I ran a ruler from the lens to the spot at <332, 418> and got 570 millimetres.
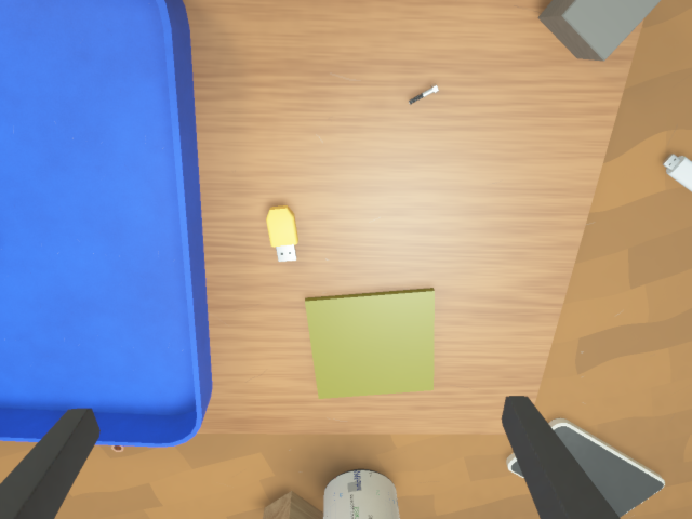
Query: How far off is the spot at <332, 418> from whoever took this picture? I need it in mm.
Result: 570 millimetres
